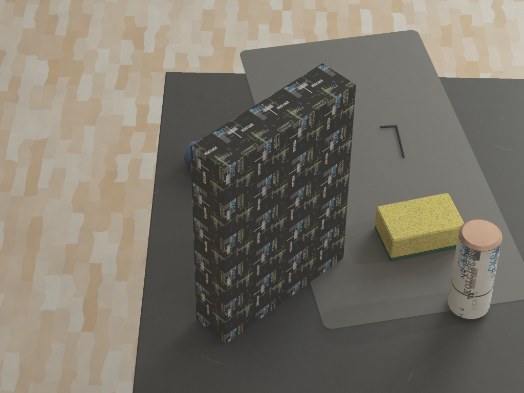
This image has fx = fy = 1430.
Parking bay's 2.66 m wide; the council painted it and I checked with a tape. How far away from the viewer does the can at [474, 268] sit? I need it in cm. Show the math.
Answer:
Actual size ≈ 5.2 cm
Edge pixels: (453, 266), (495, 273)
Apparent size = √((495 - 453)² + (273 - 266)²) = 43 px
Depth = focal length · actual size / apparent size = 1430 · 5.2 / 43 = 172.9 cm
